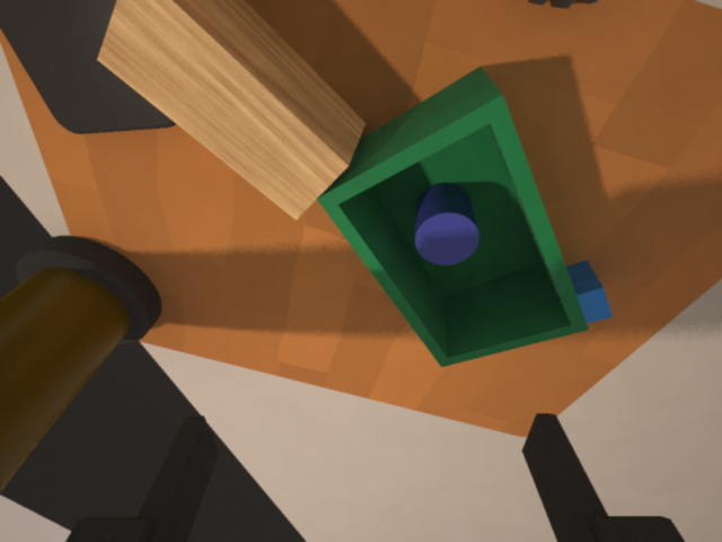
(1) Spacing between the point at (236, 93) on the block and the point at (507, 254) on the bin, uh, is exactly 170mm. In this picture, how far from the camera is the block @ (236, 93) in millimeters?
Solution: 127mm from the camera.
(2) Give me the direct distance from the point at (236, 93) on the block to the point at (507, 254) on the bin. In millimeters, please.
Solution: 170mm
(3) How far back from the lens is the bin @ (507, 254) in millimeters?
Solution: 216mm from the camera.
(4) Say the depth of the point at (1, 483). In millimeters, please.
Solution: 187mm.
